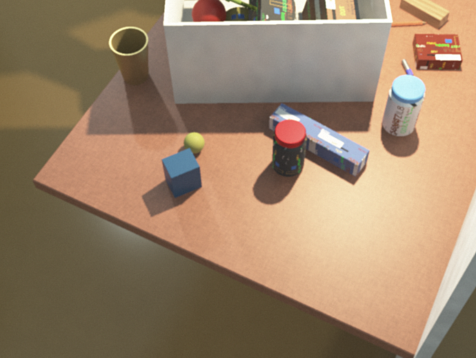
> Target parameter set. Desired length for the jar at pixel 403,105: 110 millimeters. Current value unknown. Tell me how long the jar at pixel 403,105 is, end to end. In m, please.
0.12m.
